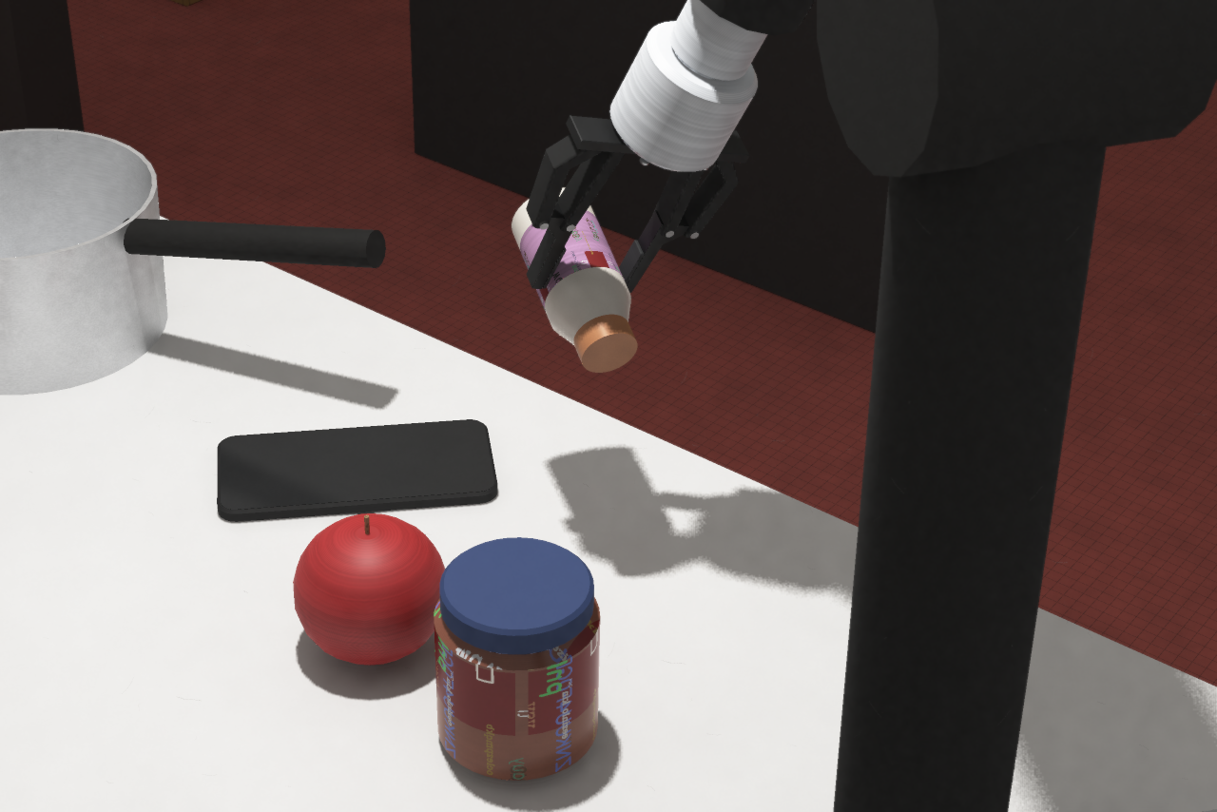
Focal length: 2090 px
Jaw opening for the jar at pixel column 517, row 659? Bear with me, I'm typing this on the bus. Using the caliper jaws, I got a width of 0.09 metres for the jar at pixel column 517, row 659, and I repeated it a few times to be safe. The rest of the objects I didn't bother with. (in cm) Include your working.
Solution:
True size ≈ 9.0 cm (your figure)
No estimate is needed, so the answer is 9.0 cm.
